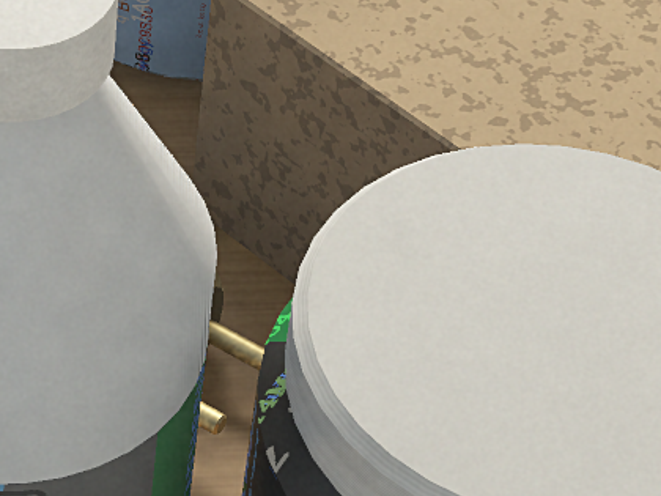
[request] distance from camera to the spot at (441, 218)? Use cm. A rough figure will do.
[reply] 41 centimetres
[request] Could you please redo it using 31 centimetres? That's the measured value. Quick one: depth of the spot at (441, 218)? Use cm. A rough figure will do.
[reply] 31 centimetres
